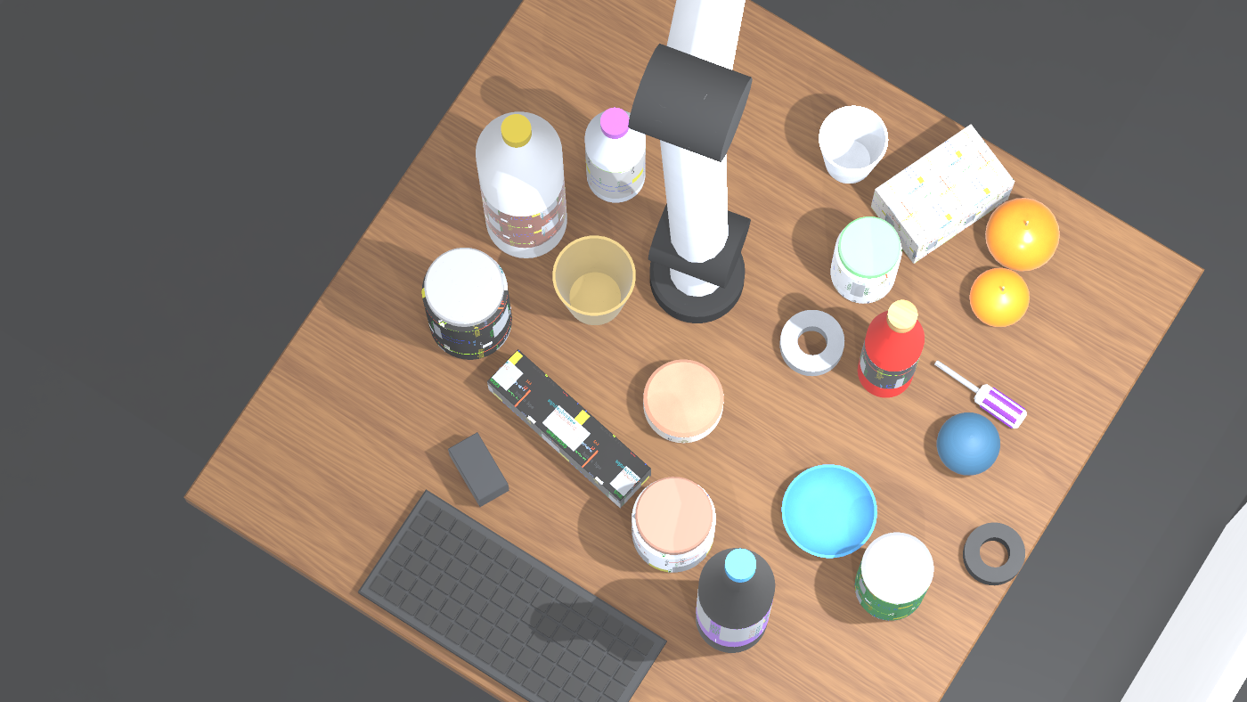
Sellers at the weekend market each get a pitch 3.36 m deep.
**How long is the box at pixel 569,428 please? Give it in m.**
0.19 m.

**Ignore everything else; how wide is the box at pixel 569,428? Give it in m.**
0.05 m.

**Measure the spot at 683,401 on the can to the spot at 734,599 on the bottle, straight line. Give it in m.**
0.31 m.

